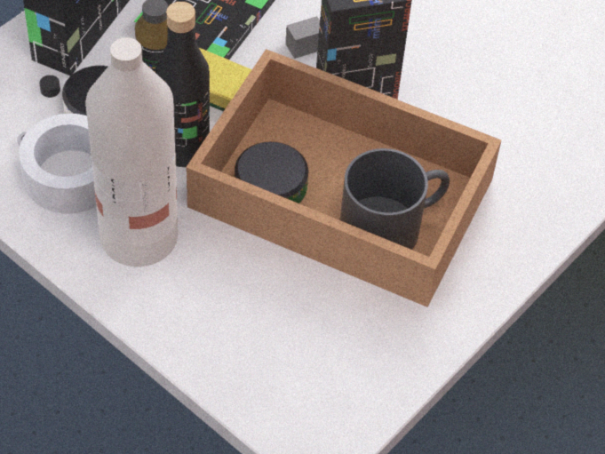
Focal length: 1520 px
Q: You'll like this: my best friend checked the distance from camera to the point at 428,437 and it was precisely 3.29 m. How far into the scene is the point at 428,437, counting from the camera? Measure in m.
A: 3.29 m.
